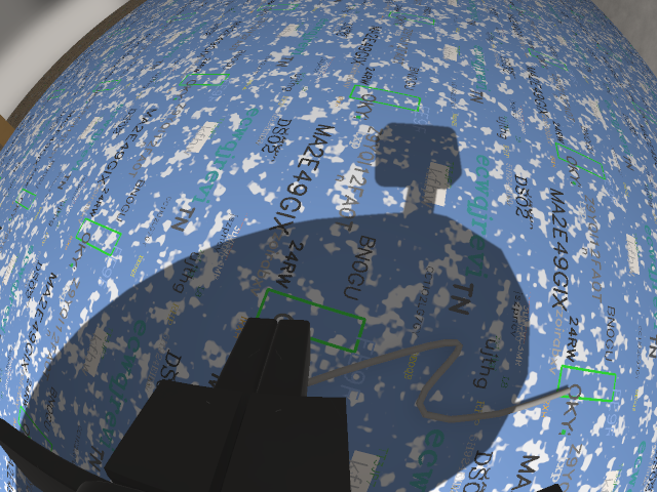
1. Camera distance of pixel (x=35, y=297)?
Approx. 170 millimetres
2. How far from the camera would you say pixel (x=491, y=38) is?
Approx. 267 millimetres
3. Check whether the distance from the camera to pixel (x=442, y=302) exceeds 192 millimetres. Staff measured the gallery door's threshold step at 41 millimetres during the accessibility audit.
No
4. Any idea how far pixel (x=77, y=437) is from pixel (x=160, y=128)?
Approx. 262 millimetres
